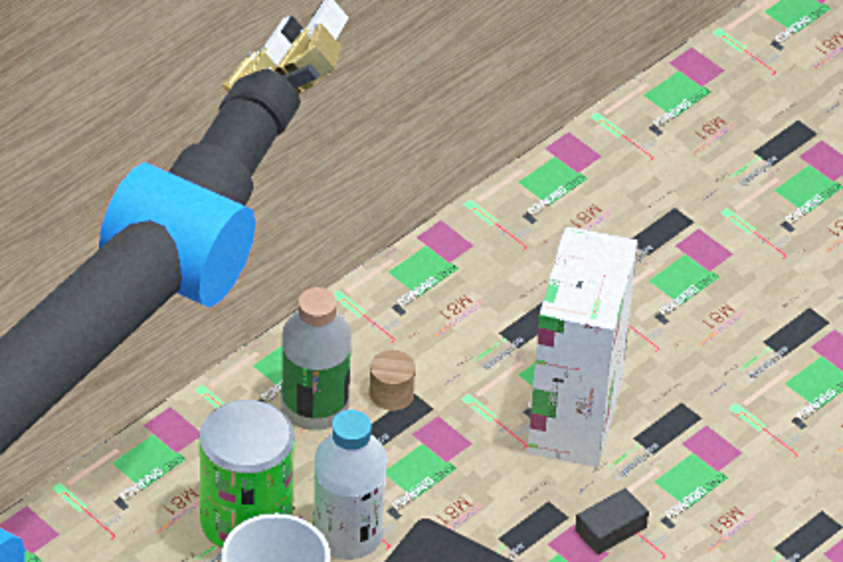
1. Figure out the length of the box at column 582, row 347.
0.19 m
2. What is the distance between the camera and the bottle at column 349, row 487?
3.18 m
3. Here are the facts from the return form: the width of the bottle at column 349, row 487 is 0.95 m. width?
About 0.05 m, going by the photo. Is 0.95 m a typo?
